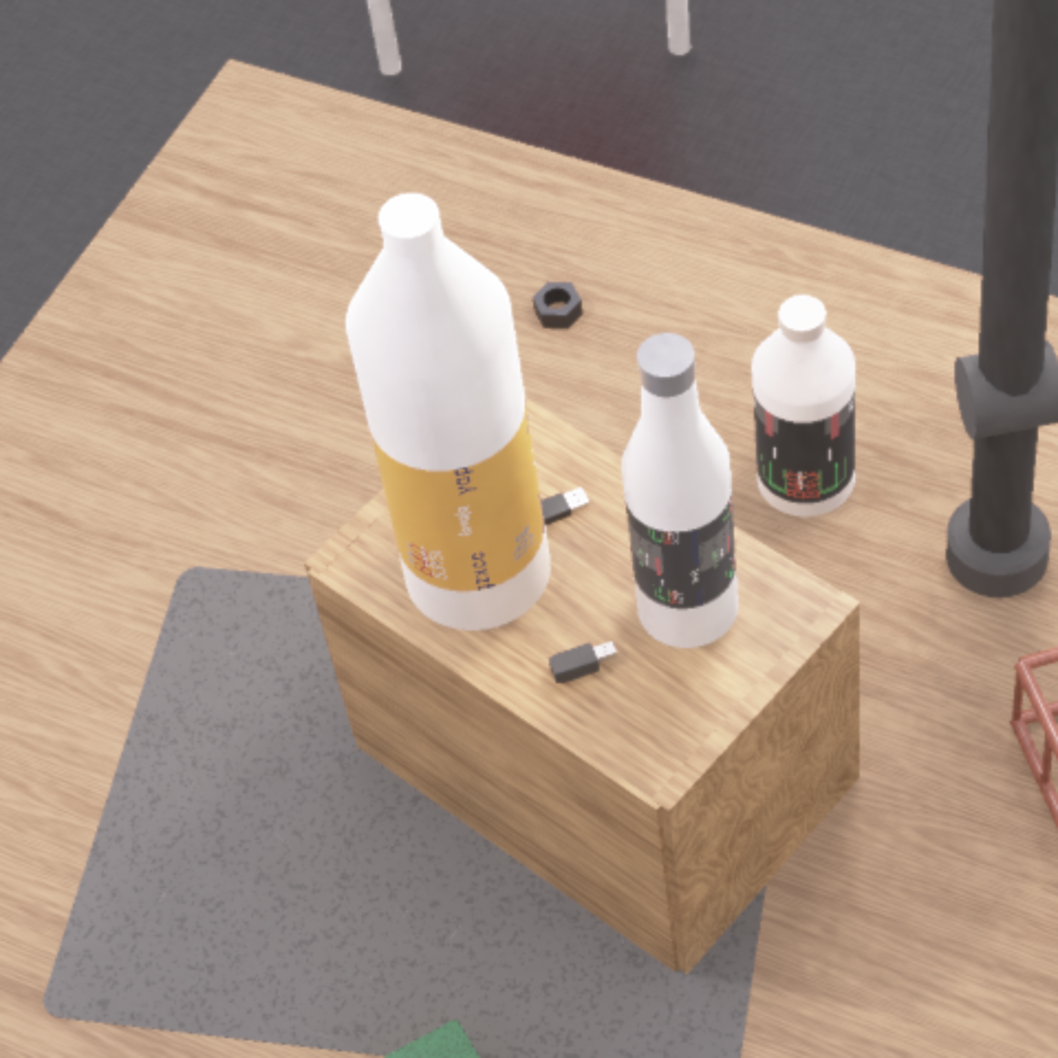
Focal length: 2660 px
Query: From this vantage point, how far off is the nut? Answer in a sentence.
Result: The depth of the nut is 199cm.
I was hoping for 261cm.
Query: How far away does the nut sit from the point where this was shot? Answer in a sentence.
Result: The distance between the lens and the nut is 199cm.
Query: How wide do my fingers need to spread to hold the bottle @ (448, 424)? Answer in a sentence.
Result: Width-wise, the bottle @ (448, 424) comes in at 8cm.
